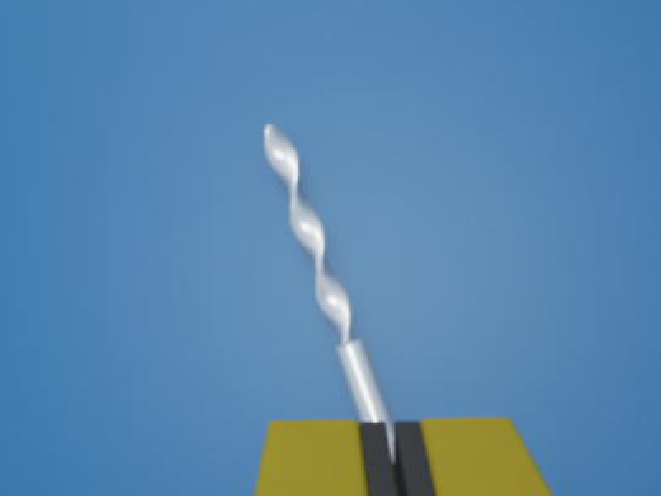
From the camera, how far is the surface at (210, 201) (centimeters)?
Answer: 13.1 cm
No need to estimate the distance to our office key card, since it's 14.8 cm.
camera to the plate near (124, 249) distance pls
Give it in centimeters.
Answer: 13.2 cm
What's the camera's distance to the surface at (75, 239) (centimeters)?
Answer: 13.2 cm
